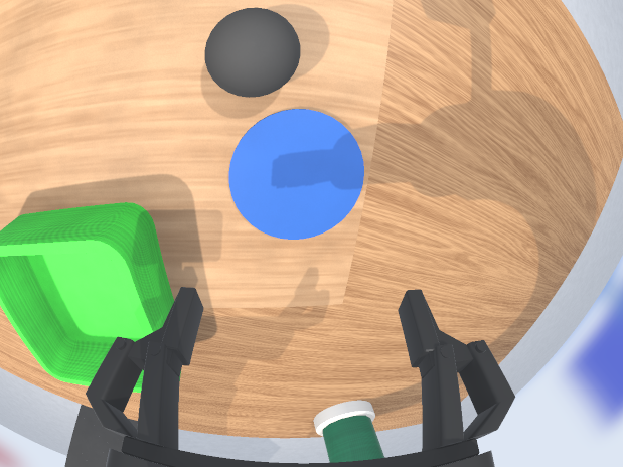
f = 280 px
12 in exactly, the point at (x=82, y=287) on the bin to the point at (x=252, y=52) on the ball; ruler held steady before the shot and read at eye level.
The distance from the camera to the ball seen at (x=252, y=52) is 5.3 in.
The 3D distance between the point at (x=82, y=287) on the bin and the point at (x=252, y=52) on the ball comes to 12 in.
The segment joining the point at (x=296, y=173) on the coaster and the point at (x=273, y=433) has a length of 21.3 in.
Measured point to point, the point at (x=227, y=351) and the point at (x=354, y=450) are 11.5 in apart.
